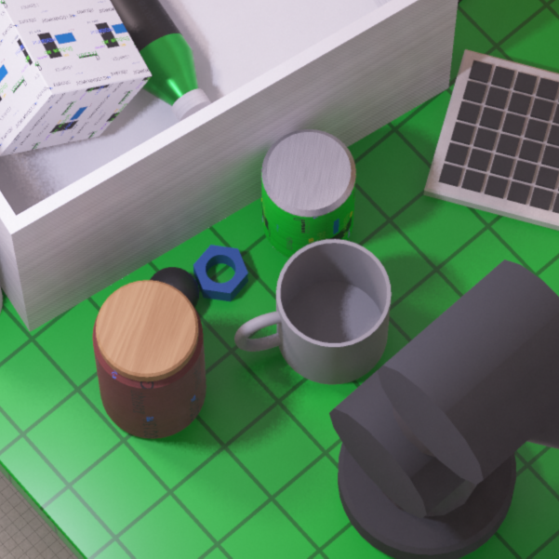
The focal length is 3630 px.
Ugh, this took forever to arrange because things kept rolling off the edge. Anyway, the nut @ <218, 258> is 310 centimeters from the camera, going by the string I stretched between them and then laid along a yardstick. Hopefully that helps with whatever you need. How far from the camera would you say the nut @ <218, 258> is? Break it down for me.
Depth = 310.0 cm (from the question)
No estimate is needed, so the answer is 310.0 cm.
